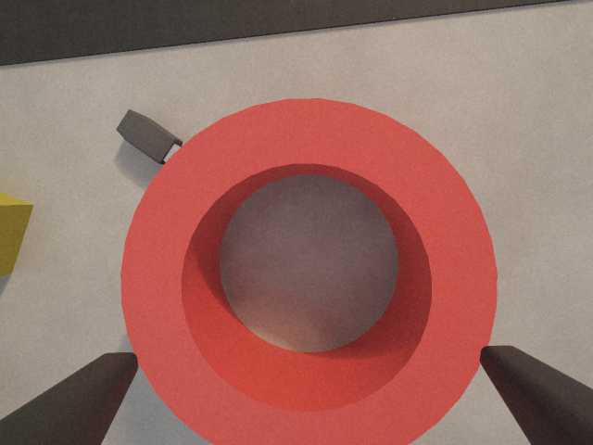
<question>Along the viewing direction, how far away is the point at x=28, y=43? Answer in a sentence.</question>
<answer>It's roughly 16.7 cm from the lens.</answer>
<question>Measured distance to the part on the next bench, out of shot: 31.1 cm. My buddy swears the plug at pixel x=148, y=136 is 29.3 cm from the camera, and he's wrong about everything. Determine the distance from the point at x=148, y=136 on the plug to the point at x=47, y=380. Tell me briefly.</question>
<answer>11.8 cm</answer>
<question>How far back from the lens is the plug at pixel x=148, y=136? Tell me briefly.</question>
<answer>15.8 cm from the camera.</answer>
